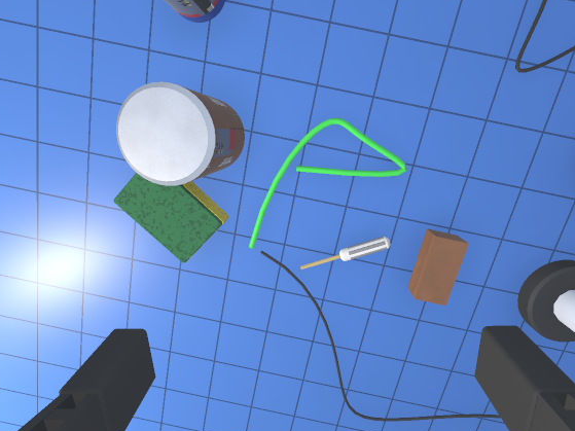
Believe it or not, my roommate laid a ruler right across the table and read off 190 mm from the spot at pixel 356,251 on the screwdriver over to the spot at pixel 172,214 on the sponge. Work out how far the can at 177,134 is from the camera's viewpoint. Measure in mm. Depth: 225 mm.
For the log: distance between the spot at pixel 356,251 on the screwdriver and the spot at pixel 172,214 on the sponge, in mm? It's 190 mm, as stated.
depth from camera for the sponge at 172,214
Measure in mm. It's 319 mm away.
